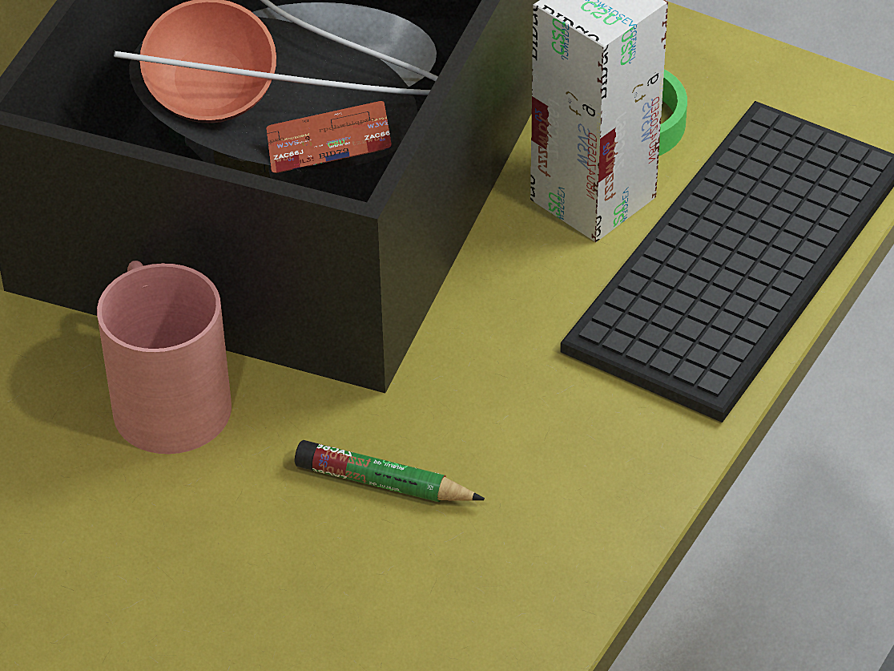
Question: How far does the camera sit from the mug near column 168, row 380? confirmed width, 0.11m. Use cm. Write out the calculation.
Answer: Actual size = 11.0 cm (given)
Edge pixels: (105, 362), (225, 349)
Apparent size = √((225 − 105)² + (362 − 349)²) = 121 px
Focal length ≈ 2640 px
Distance from the camera = focal length × actual size / apparent size = 2640 × 11.0 / 121 = 240.0 cm
